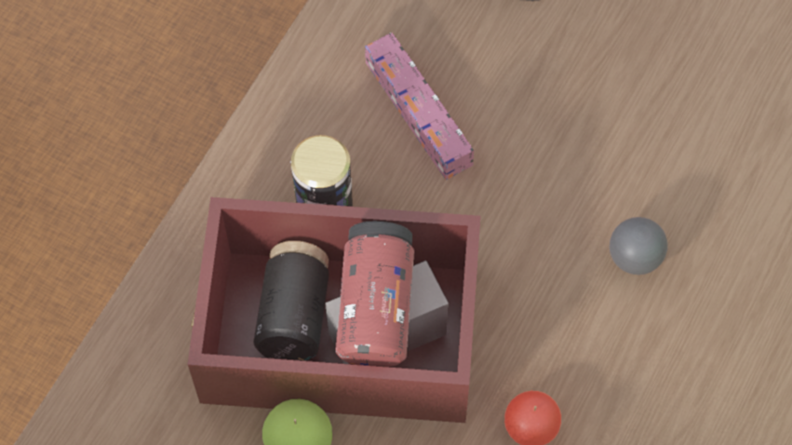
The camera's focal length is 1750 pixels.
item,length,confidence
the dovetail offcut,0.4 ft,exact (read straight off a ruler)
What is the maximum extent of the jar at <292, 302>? approximately 0.4 ft
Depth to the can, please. approximately 6.4 ft
